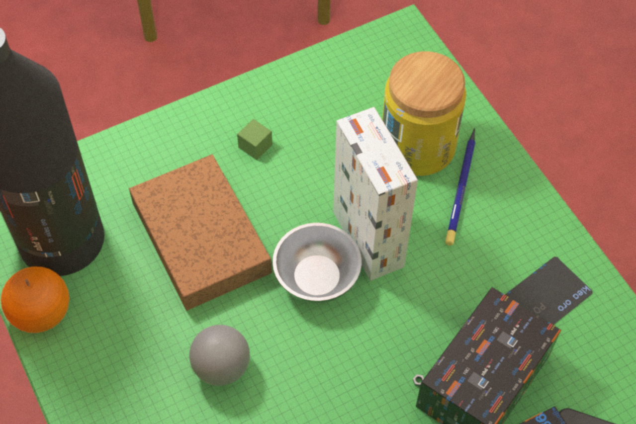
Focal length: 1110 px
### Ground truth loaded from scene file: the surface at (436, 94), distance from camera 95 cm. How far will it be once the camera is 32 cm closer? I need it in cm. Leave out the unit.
63

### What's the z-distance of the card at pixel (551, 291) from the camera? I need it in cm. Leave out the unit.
96.6

